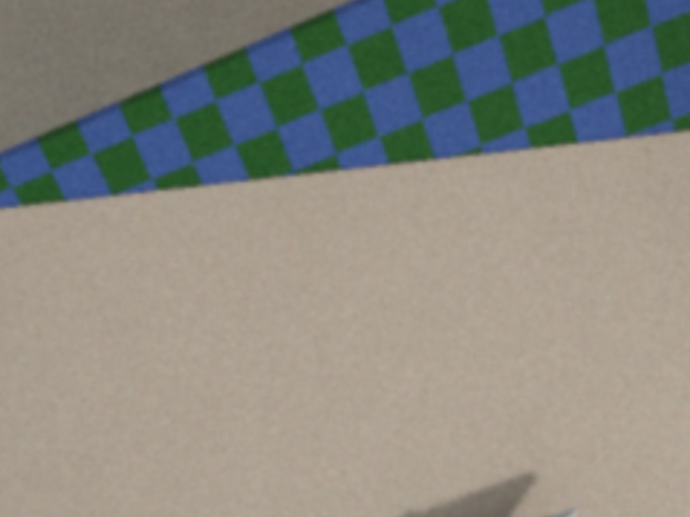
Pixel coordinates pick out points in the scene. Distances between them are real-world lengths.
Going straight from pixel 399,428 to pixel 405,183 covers 2.8 inches.
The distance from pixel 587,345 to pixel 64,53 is 32.1 inches.
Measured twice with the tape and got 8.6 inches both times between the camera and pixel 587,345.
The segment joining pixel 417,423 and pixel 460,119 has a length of 3.2 inches.
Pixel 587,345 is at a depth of 8.6 inches.
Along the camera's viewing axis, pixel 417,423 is 8.8 inches out.
